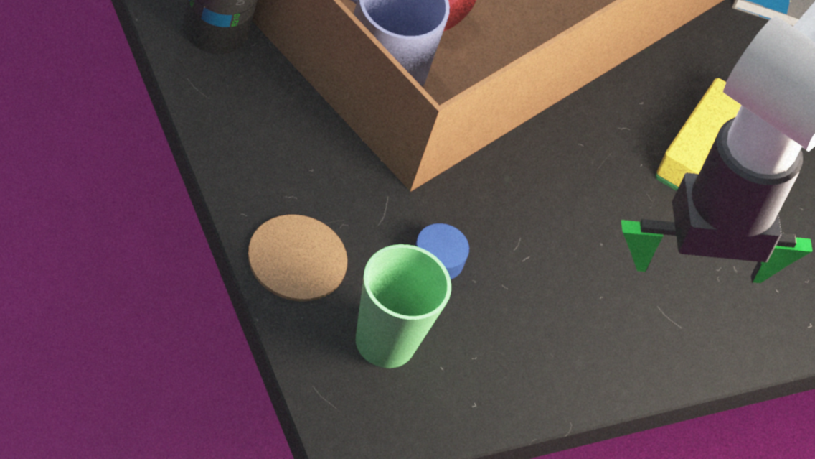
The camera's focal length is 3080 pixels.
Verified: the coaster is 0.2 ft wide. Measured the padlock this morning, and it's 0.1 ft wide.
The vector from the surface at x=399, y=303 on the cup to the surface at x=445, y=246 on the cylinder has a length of 0.2 ft.
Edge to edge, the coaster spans 0.2 ft.
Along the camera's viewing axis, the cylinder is 6.2 ft out.
